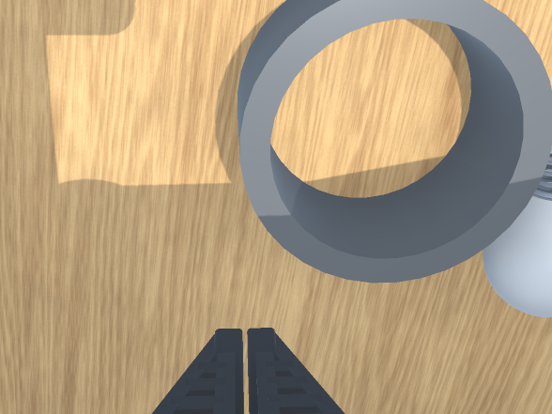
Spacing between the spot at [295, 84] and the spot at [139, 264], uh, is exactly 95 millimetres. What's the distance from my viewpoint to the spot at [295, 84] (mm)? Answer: Roughly 244 millimetres
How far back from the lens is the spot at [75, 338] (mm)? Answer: Roughly 284 millimetres
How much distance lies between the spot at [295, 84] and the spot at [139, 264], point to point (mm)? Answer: 95 millimetres
